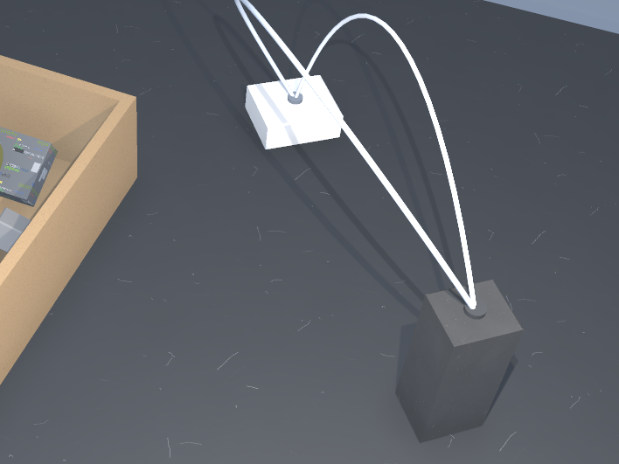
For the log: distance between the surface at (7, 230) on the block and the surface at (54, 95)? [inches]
About 7.4 inches.
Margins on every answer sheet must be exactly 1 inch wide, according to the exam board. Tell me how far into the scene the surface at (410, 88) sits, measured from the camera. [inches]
About 53.2 inches.
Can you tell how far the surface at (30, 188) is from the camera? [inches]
About 43.7 inches.
